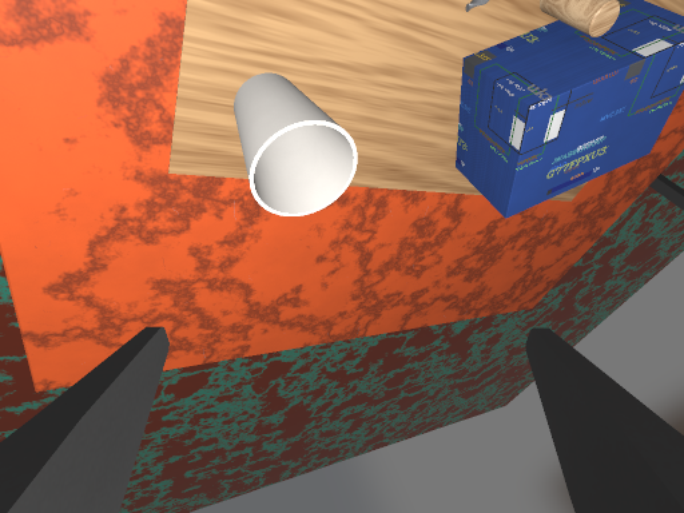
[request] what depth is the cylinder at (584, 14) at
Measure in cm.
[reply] 34.5 cm
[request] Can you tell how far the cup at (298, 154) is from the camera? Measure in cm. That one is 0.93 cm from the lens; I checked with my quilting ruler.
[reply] About 34.9 cm, going by the photo. Is 0.93 cm a typo?
